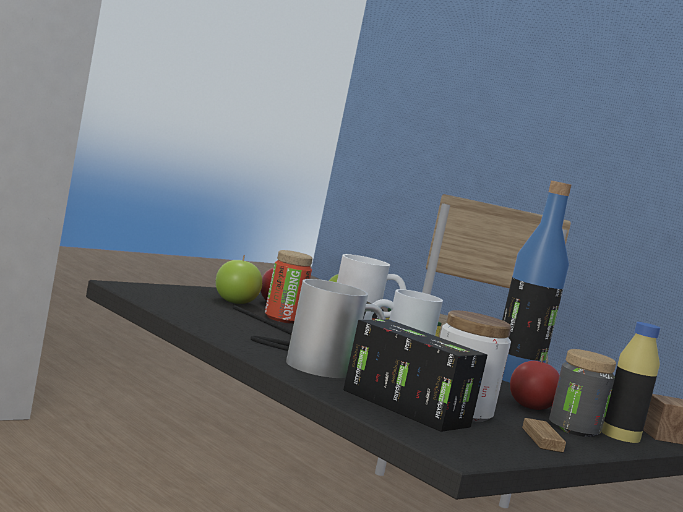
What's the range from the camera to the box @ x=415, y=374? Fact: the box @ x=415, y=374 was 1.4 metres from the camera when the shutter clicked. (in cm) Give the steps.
Distance from the camera ~ 140.0 cm (as stated)
Answer: 140.0 cm
